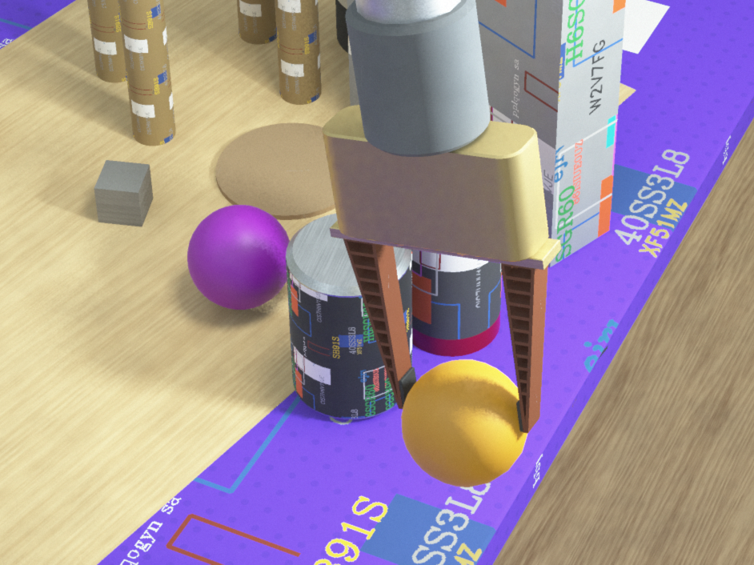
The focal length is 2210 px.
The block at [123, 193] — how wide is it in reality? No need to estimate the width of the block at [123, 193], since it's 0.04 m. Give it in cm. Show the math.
Actual size ≈ 4.0 cm (from the question)
There's nothing to calculate: the width is 4.0 cm.
